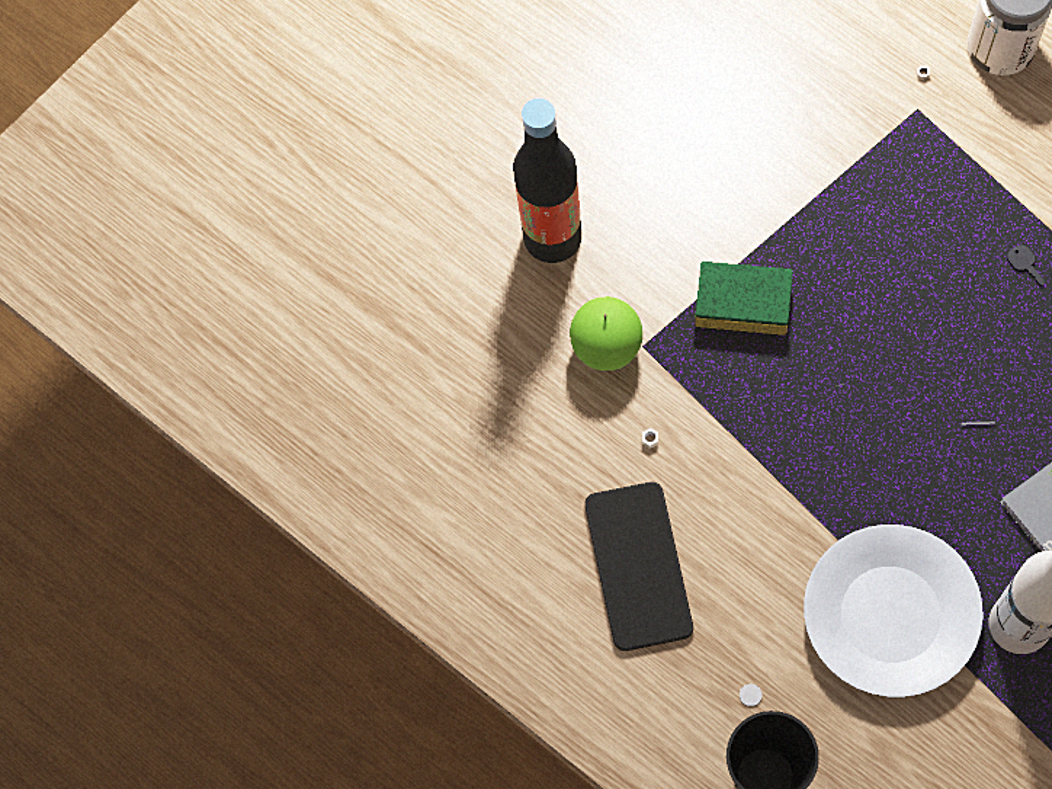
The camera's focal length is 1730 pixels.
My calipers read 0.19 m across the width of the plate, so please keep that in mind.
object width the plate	0.19 m
